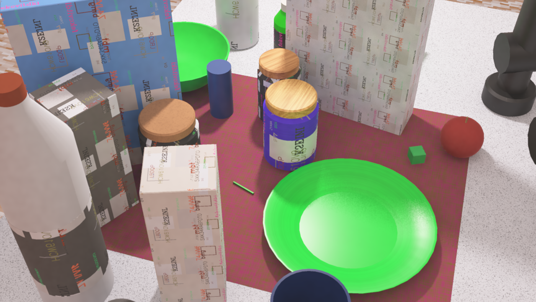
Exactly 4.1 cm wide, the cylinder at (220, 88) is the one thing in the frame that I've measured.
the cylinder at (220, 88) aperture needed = 4.1 cm
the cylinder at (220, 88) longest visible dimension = 10.7 cm
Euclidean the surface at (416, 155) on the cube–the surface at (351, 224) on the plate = 17.7 cm
